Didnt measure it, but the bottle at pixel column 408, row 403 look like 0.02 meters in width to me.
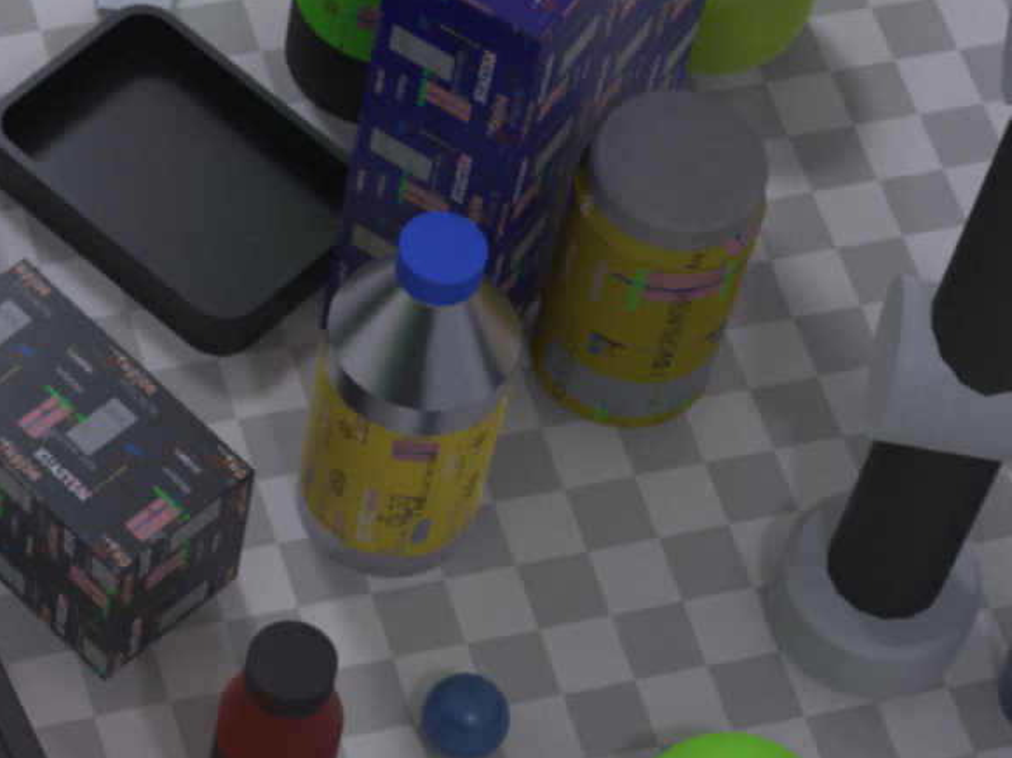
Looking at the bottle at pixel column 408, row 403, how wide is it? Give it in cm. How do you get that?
Depth ~ 133.5 cm
Opposite edges: (318, 371), (501, 416)
Size in the image = sqrt((501 - 318)**2 + (416 - 371)**2) = 188 px
Focal length ~ 3820 px
Real size = depth * size in the image / focal length = 133.5 * 188 / 3820 = 6.6 cm
